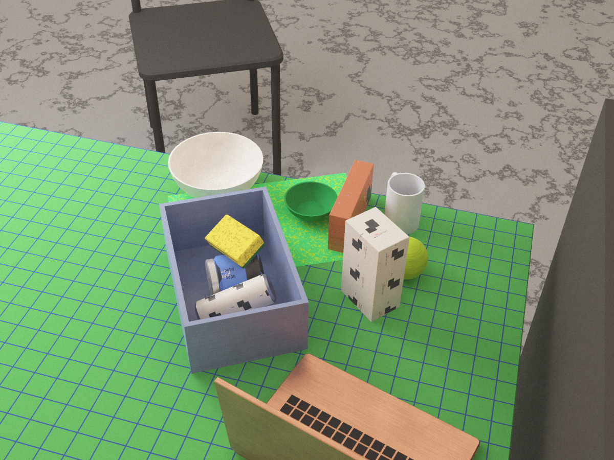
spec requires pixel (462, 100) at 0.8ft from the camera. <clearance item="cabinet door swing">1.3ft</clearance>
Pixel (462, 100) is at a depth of 9.8ft.
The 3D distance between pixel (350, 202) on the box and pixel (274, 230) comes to 0.5ft.
